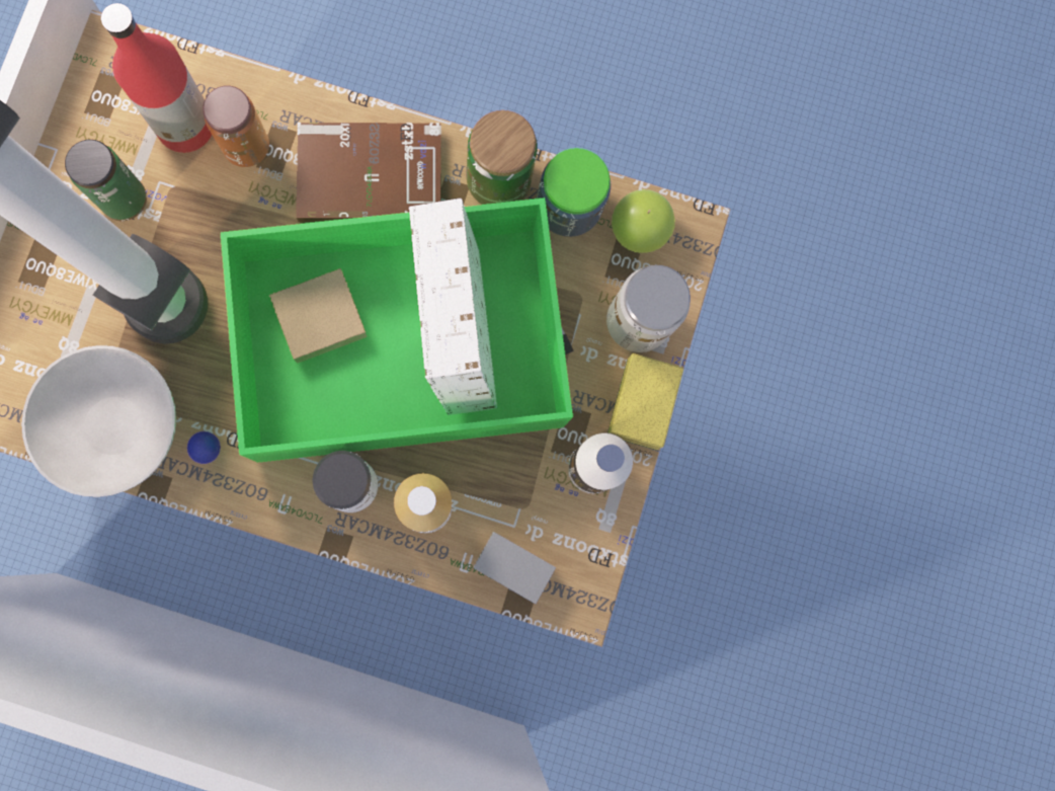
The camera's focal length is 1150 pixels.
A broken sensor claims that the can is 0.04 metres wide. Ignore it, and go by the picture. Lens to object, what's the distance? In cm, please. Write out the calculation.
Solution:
Actual span ≈ 7.3 cm
Opposite edges: (314, 470), (375, 491)
Apparent span = √((375 - 314)² + (491 - 470)²) = 65 px
Depth = focal length × actual span / apparent span = 1150 × 7.3 / 65 = 129.2 cm
